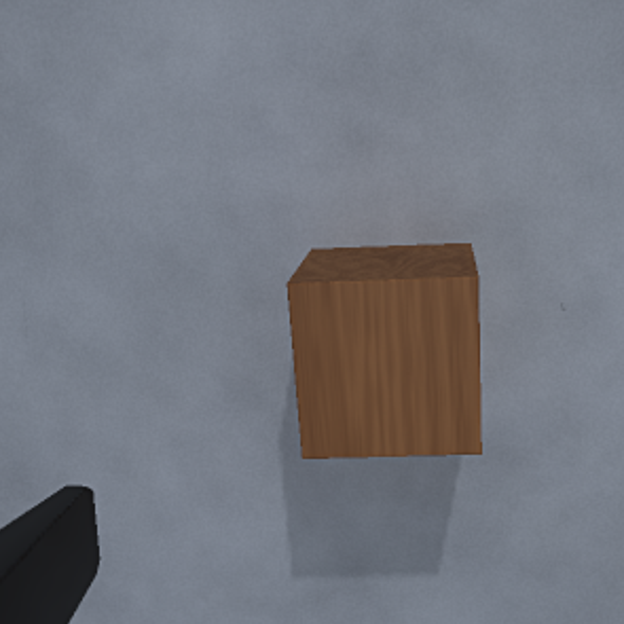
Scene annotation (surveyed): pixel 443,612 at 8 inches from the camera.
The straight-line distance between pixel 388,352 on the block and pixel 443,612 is 3 inches.
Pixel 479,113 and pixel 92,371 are 4 inches apart.
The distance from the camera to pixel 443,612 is 8 inches.
